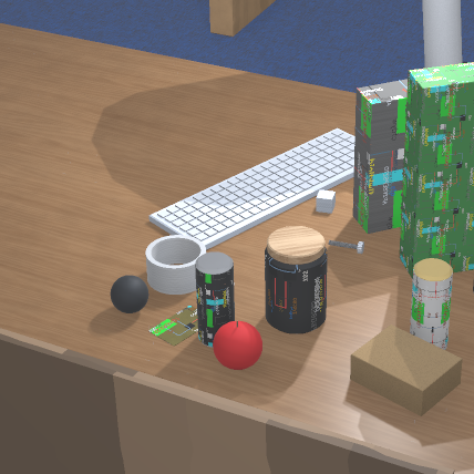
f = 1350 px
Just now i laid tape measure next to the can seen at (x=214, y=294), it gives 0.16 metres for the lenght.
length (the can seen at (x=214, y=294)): 0.16 metres
